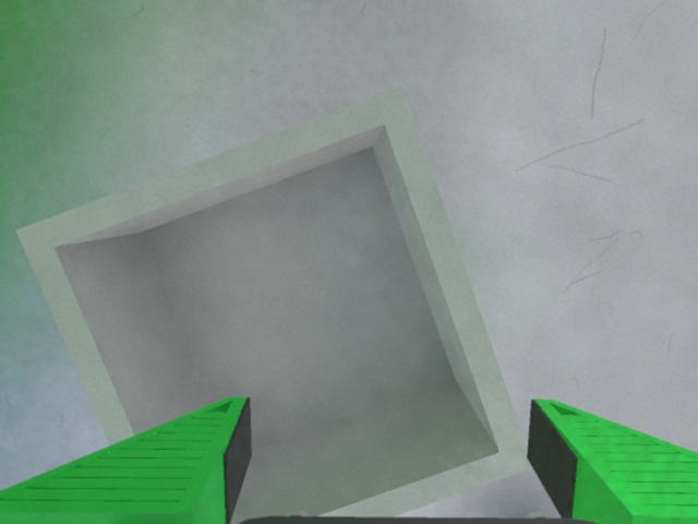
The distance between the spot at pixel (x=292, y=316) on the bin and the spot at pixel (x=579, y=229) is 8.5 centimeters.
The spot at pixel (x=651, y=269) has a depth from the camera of 16.2 centimeters.
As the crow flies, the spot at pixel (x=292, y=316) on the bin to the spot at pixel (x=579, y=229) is 8.5 centimeters.
